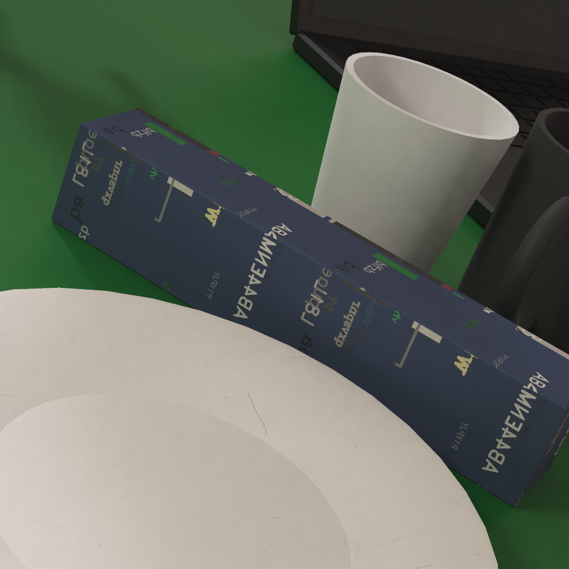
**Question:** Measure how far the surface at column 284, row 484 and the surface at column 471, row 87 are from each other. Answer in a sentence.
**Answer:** I get 21.8cm.

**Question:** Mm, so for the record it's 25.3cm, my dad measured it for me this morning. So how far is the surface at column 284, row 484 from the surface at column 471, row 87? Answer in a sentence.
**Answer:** It comes to 25.3cm.

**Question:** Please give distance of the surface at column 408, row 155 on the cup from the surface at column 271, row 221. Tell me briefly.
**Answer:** Straight line: 7.4cm.

